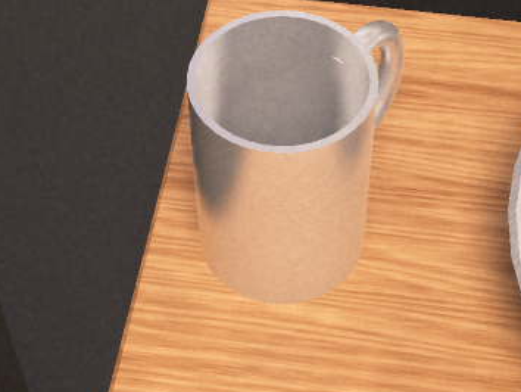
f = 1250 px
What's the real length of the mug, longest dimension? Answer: ~11.3 centimeters
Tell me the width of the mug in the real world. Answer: ~6.4 centimeters
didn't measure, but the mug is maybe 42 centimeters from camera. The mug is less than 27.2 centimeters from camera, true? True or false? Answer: false
